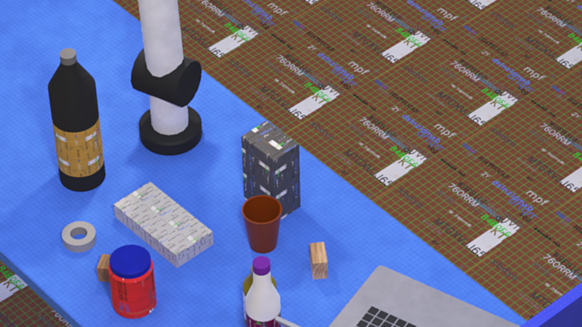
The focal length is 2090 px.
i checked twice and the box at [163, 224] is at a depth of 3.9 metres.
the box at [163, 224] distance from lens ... 3.9 metres
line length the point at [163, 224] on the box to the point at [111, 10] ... 0.7 metres
